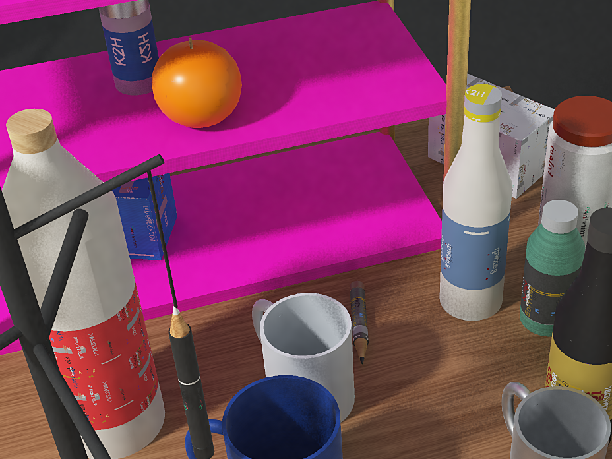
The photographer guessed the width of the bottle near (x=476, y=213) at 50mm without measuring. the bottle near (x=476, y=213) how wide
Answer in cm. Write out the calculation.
Distance from the camera ~ 92.8 cm
Edges: (442, 200), (510, 203)
Size in the image = sqrt((510 - 442)**2 + (203 - 200)**2) = 68 px
Focal length ~ 1080 px
Actual size = distance from the camera * size in the image / focal length = 92.8 * 68 / 1080 = 5.8 cm
